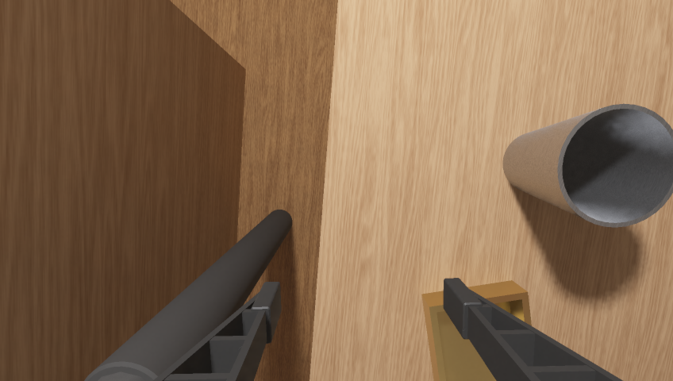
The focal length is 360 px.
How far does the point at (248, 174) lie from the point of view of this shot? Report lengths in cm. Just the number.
124.6

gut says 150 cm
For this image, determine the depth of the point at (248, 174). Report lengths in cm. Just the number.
124.6

